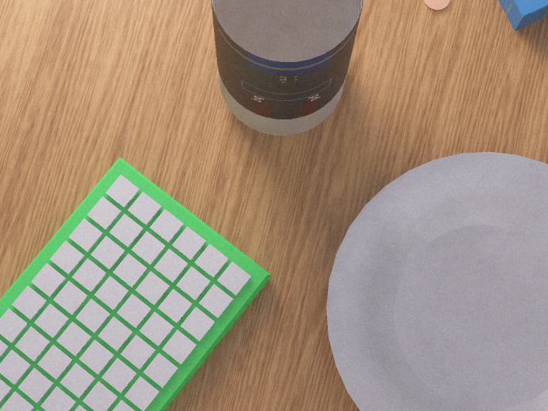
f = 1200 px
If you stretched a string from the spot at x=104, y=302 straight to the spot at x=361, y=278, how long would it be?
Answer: roughly 6.7in
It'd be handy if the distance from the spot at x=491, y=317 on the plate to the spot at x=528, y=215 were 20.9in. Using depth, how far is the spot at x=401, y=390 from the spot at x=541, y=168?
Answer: roughly 6.9in
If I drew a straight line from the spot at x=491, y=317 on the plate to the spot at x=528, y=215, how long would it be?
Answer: roughly 2.9in
